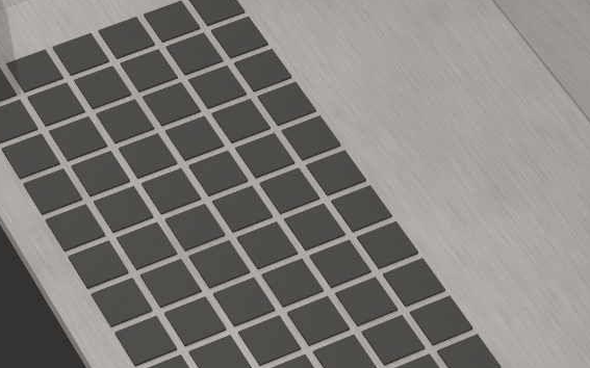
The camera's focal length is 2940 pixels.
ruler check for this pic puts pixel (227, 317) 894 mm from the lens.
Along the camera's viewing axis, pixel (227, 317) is 894 mm out.
